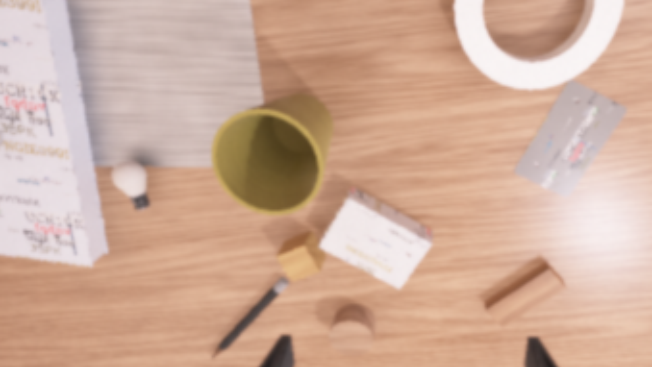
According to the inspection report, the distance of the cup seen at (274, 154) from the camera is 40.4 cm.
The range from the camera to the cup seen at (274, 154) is 40.4 cm.
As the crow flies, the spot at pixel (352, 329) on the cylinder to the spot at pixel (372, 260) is 7.9 cm.
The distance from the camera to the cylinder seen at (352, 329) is 45.6 cm.
